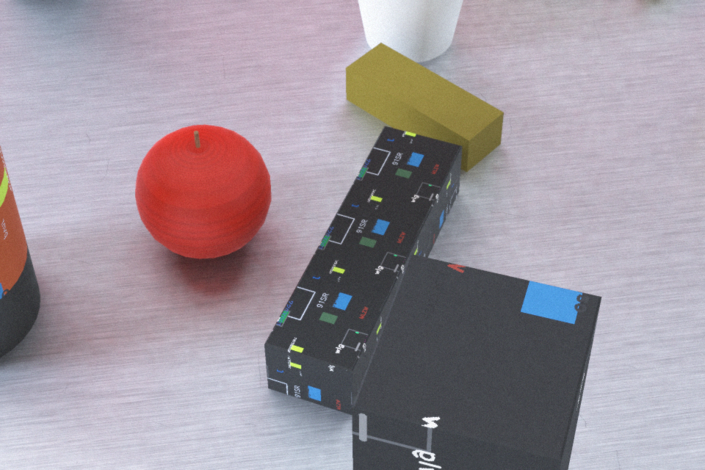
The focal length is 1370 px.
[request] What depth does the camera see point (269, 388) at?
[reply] about 27.8 inches
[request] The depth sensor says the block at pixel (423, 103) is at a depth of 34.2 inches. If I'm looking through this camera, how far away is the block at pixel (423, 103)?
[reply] 34.2 inches
